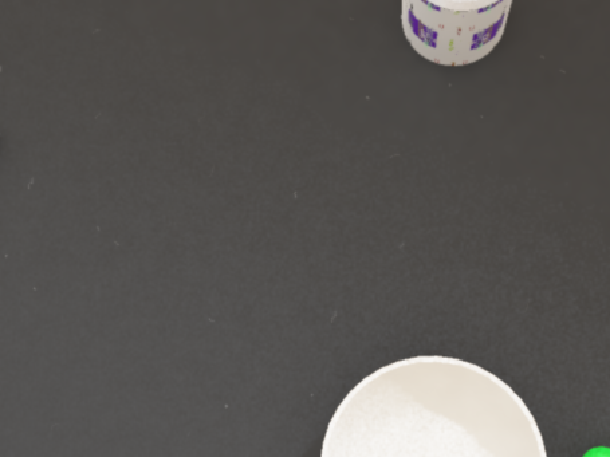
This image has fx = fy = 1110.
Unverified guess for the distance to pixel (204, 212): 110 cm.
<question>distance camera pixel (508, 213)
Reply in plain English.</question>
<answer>The camera is 77.6 cm from pixel (508, 213).</answer>
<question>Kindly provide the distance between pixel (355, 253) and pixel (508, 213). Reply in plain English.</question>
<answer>The distance is about 11 cm.</answer>
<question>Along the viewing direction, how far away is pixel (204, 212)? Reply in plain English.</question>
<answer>I'd say 79.2 cm.</answer>
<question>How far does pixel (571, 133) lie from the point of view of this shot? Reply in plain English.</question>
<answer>Pixel (571, 133) sits about 78.4 cm away.</answer>
